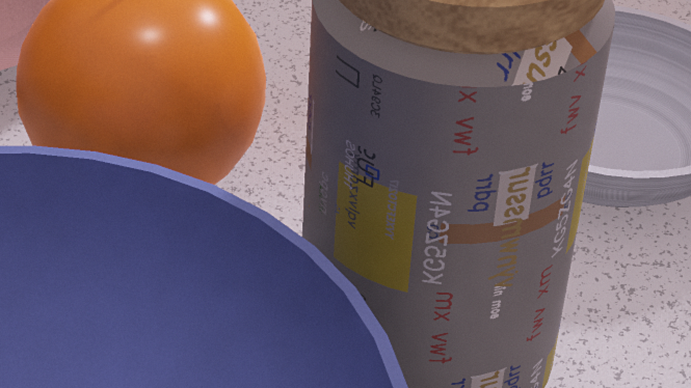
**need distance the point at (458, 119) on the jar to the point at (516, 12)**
2.7 cm

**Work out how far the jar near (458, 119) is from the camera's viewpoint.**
33.6 cm

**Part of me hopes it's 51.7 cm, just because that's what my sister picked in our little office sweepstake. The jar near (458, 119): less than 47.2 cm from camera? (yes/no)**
Yes

